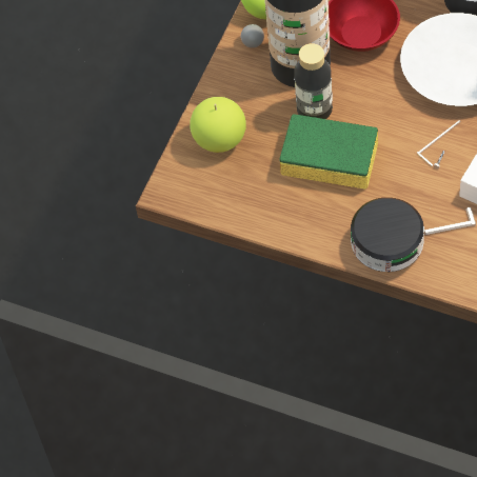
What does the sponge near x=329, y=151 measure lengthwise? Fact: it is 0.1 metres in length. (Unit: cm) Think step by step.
Actual size ≈ 10.0 cm (from the question)
So the length is 10.0 cm.
